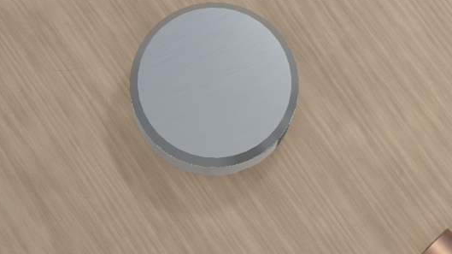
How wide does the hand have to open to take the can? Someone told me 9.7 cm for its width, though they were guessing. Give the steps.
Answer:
Depth ≈ 76.6 cm
Opposite edges: (130, 89), (298, 89)
Span in pixels = 298 - 130 = 168 px
Focal length ≈ 1530 px
Physical span = depth × span in pixels / focal length = 76.6 × 168 / 1530 = 8.4 cm
